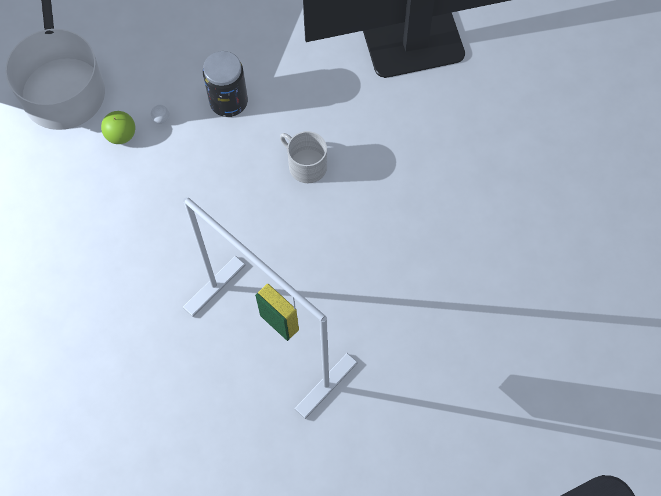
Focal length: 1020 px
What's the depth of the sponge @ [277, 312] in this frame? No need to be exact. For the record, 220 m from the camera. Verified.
I think there's been a mix-up: it looks like 1.8 m, not 220 m.
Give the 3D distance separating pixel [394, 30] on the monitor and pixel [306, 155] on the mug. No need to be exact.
approx. 0.4 m
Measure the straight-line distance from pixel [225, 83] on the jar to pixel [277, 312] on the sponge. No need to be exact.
approx. 0.6 m
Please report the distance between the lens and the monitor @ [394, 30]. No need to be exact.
approx. 2.4 m
